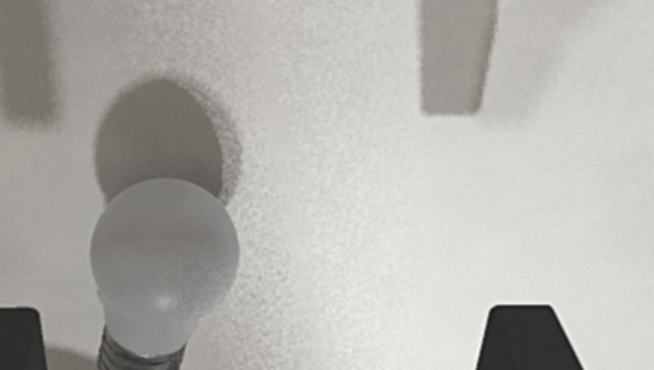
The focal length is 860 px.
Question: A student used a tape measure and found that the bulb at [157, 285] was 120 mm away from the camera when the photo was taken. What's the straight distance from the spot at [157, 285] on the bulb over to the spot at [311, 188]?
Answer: about 33 mm

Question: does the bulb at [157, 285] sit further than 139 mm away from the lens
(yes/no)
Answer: no

